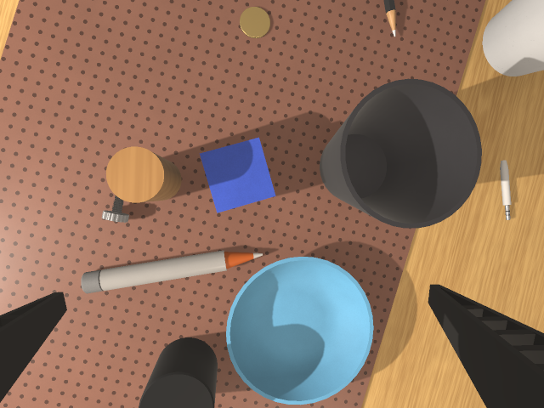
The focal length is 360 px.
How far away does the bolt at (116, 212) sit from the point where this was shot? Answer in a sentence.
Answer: The range from the camera to the bolt at (116, 212) is 27.9 cm.
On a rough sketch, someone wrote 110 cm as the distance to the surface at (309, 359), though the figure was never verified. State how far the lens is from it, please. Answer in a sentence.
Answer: The surface at (309, 359) has a depth from the camera of 30.7 cm.
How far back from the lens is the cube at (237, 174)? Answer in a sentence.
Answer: The distance between the lens and the cube at (237, 174) is 25.8 cm.
